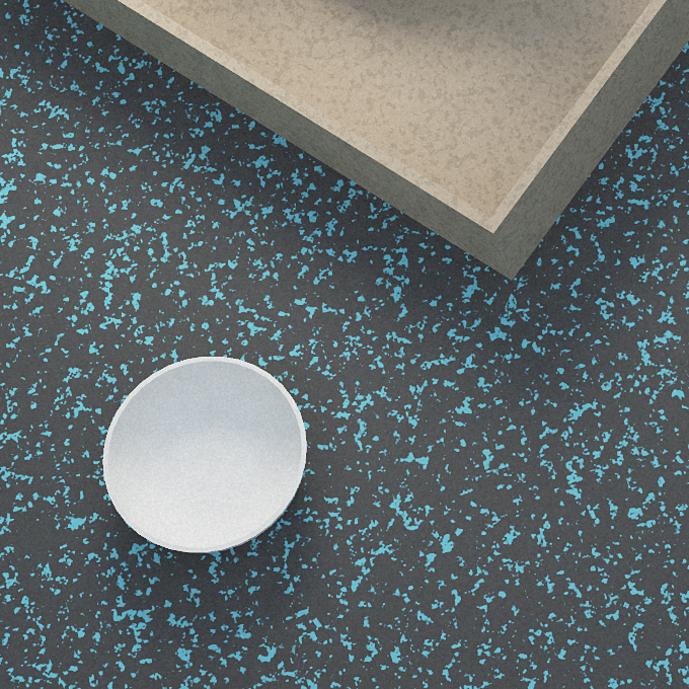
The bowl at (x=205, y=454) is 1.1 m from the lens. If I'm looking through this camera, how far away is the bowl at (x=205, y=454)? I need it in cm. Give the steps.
Distance from the camera ≈ 110.0 cm (from the question)
So the depth is 110.0 cm.
